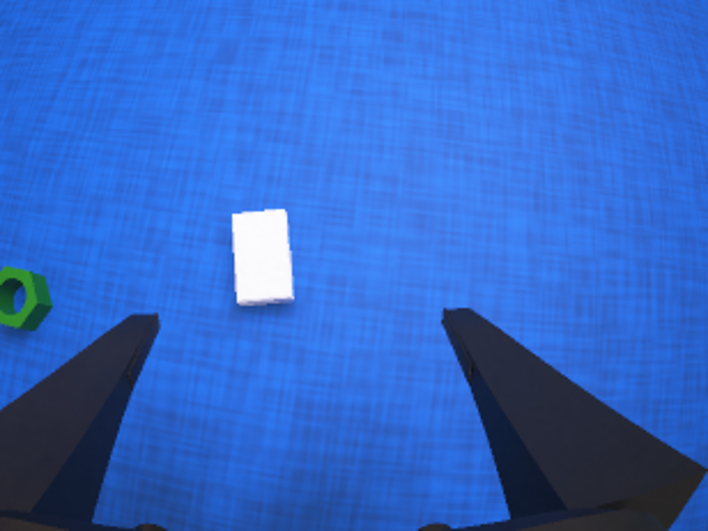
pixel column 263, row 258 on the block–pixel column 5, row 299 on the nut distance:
6in
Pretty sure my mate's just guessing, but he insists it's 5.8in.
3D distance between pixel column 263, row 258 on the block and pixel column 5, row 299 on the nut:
6in
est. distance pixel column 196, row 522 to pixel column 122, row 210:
6.8in
